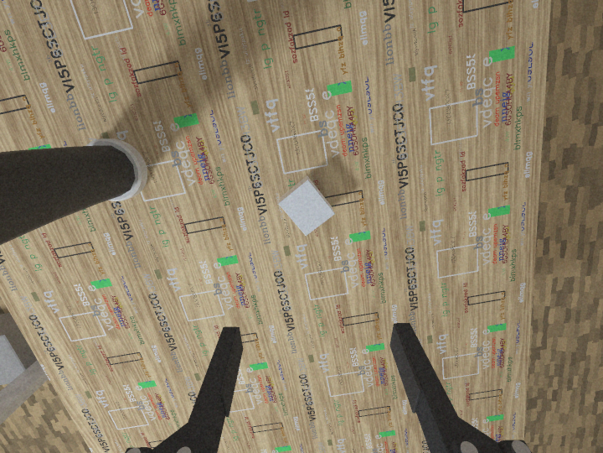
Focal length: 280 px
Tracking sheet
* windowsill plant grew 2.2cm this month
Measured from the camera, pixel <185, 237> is 45.9cm away.
